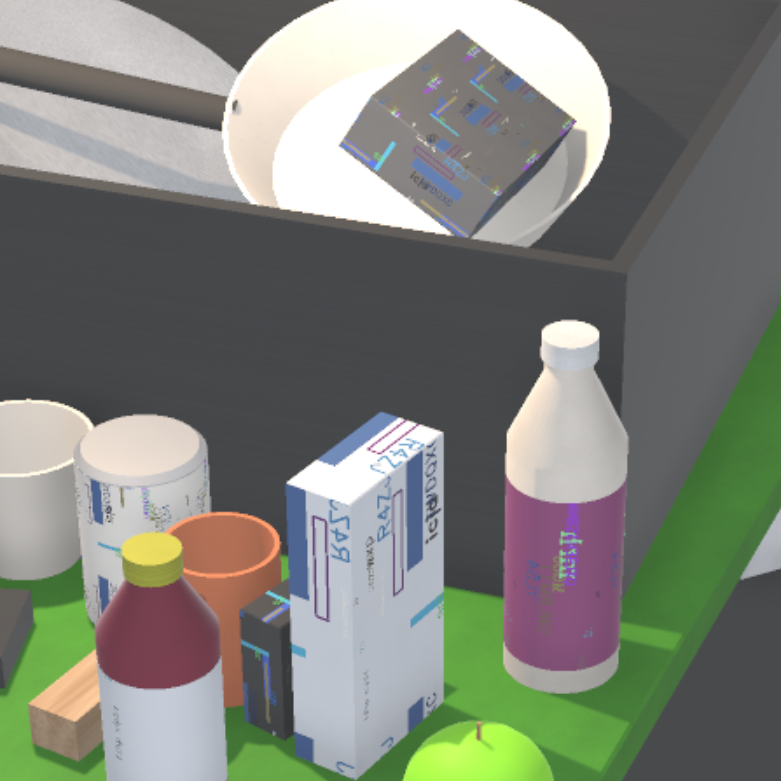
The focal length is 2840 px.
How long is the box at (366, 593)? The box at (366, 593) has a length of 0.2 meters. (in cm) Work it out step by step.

Actual size ≈ 20.0 cm (from the question)
Answer: 20.0 cm
